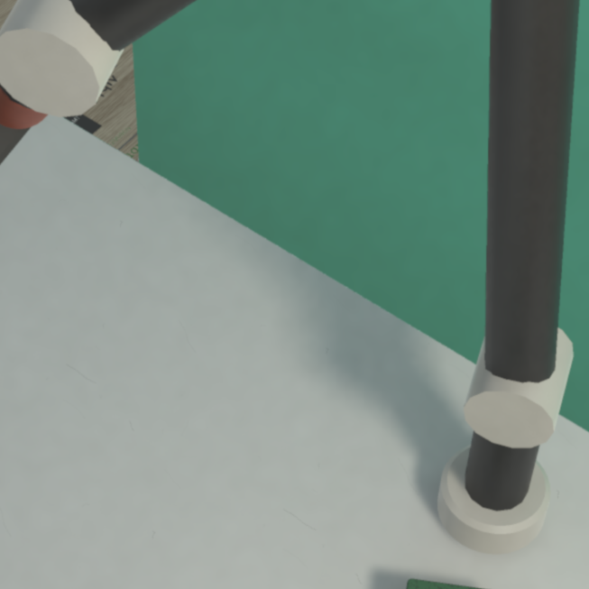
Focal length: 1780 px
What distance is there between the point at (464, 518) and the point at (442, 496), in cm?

Estimated: 2.4 centimetres.

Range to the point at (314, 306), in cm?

137.3 centimetres from the camera.

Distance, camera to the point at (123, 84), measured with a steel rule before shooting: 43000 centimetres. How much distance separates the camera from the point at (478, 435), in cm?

The point at (478, 435) sits about 117.6 centimetres away.

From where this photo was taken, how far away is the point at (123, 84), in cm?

It looks closer to 239.3 centimetres, so I'd double-check that 43000 centimetres.

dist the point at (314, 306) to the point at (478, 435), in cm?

About 23.9 centimetres.

